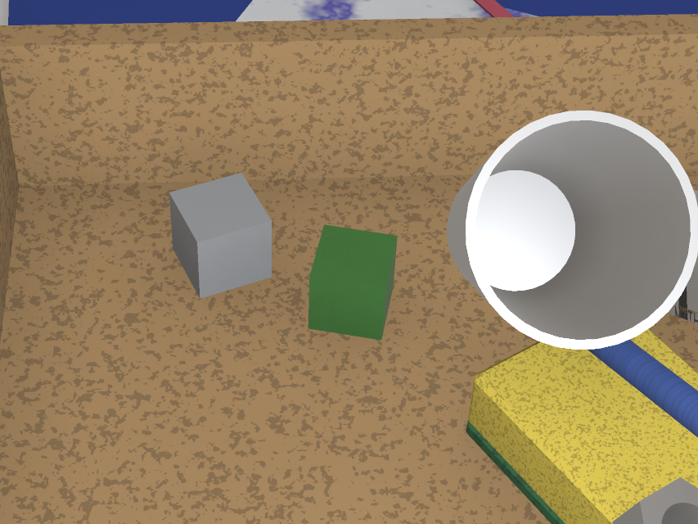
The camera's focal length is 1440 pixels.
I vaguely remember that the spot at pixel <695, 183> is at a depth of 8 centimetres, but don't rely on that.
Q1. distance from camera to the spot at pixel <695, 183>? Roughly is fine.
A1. Around 62 centimetres.

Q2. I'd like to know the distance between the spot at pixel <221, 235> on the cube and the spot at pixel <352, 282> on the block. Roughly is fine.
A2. Somewhere around 5 centimetres.

